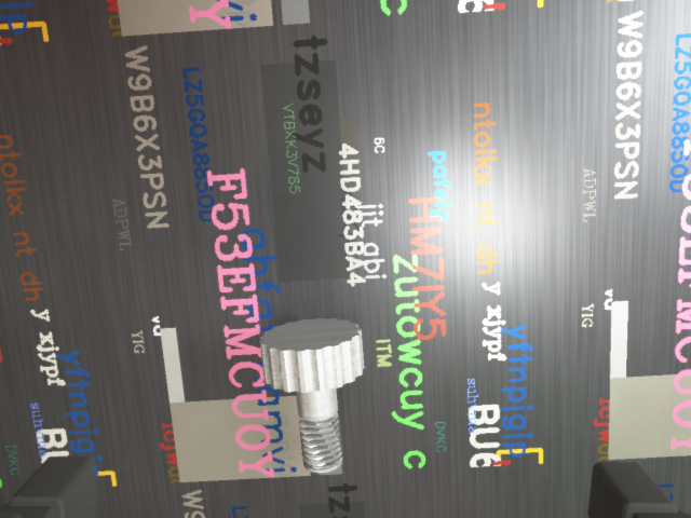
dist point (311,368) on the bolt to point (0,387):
141 millimetres
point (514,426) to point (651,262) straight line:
87 millimetres
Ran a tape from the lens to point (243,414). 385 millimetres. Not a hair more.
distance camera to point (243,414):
385 millimetres
